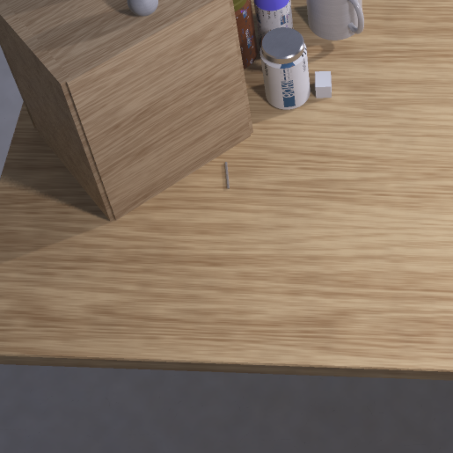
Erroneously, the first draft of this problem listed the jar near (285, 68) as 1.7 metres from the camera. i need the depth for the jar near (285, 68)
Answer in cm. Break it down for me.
True span ≈ 6.8 cm
Endpoints: (262, 70), (307, 66)
Span in the image = sqrt((307 - 262)^2 + (70 - 66)^2) = 45 px
Focal length ≈ 1090 px
Distance from the camera = focal length * true span / span in the image = 1090 * 6.8 / 45 = 164.7 cm
